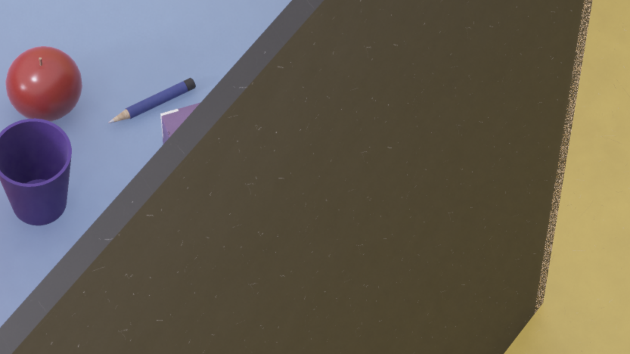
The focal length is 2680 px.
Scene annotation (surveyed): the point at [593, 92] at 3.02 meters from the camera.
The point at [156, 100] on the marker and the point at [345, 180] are 0.24 meters apart.
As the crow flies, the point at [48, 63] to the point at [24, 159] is 0.08 meters.
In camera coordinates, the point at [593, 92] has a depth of 3.02 meters.
